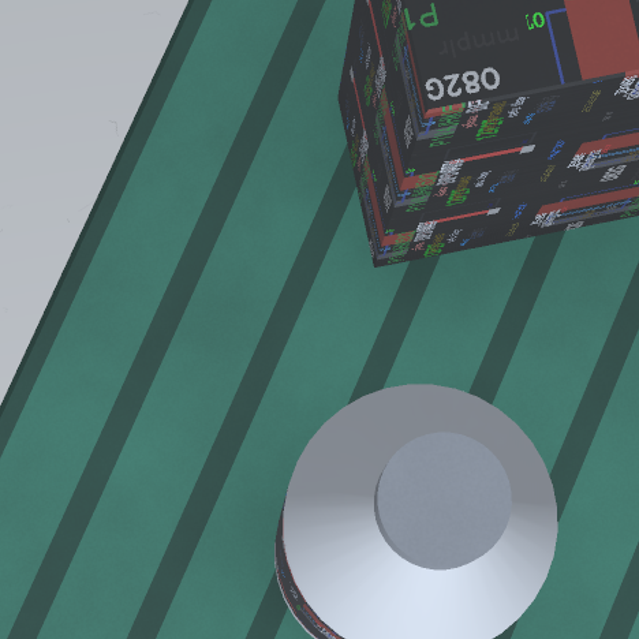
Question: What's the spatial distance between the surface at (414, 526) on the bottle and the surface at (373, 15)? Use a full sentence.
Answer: The surface at (414, 526) on the bottle and the surface at (373, 15) are 15.3 cm apart.

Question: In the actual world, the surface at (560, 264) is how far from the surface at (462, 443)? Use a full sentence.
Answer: From the surface at (560, 264) to the surface at (462, 443) it is 22.4 cm.

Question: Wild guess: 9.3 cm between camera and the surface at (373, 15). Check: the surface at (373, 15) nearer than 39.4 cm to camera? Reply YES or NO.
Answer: NO.

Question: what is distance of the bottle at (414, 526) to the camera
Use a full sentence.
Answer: The distance from the camera to the bottle at (414, 526) is 48.6 cm.

